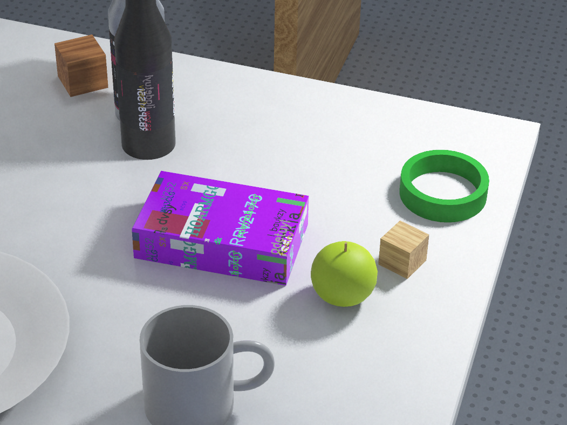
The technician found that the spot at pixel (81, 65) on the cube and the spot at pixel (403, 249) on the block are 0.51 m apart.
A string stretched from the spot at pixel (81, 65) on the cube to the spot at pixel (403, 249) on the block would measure 0.51 m.
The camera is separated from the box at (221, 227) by 1.54 m.
